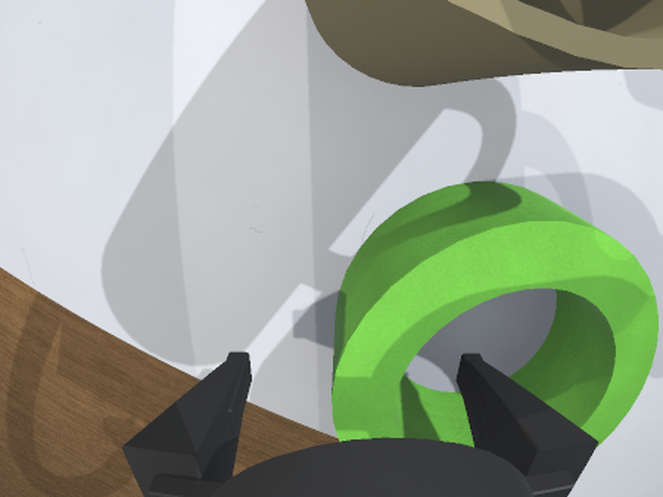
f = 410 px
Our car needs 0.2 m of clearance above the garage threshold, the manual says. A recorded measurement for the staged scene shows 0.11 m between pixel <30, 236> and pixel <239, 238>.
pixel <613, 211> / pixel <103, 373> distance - 1.4 m
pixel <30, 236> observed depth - 0.16 m
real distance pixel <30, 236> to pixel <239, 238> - 0.11 m
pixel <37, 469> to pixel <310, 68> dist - 2.24 m
